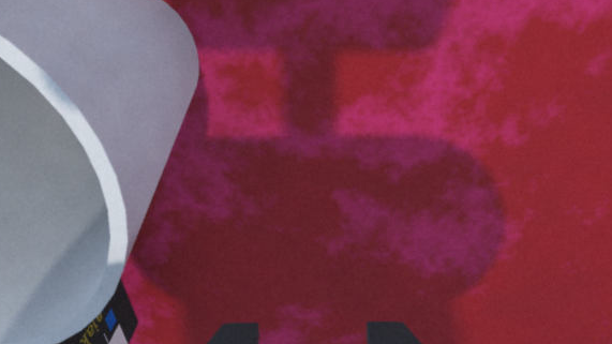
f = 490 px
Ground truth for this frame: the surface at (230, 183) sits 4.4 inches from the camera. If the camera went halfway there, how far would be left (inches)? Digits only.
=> 2.2
